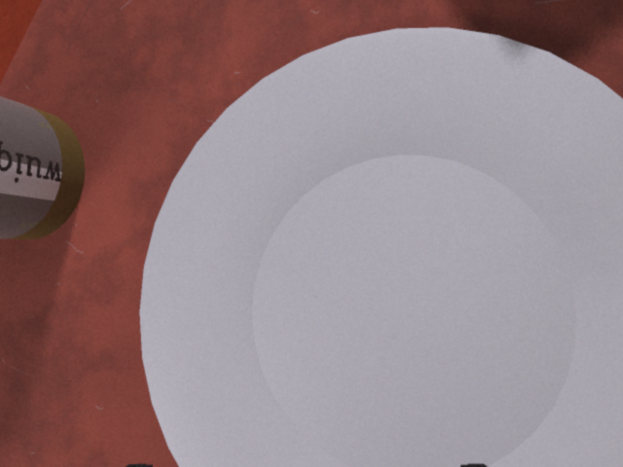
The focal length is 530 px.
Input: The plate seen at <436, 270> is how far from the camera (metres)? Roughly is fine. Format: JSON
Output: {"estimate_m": 0.21}
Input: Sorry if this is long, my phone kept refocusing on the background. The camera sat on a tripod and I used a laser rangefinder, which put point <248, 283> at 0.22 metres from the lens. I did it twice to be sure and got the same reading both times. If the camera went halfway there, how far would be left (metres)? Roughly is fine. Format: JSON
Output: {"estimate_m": 0.11}
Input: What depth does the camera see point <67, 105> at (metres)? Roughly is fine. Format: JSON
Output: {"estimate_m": 0.26}
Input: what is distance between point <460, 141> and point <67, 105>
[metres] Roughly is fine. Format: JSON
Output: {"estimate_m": 0.18}
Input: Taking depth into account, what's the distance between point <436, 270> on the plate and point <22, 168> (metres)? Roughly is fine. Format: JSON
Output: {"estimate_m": 0.17}
